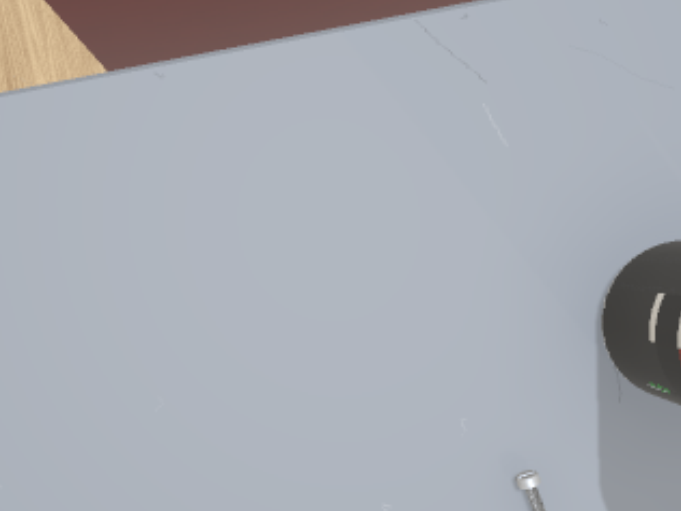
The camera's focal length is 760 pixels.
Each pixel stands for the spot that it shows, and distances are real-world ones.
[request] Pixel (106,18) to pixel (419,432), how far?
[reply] 698 mm
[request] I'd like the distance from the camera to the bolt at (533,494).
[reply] The camera is 261 mm from the bolt at (533,494).
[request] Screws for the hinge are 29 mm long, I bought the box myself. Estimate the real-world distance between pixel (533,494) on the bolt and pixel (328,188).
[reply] About 124 mm.
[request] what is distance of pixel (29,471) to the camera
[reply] Estimated at 250 mm.
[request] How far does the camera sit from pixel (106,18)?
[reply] Maybe 818 mm.
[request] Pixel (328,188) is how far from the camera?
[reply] Looks like 259 mm.
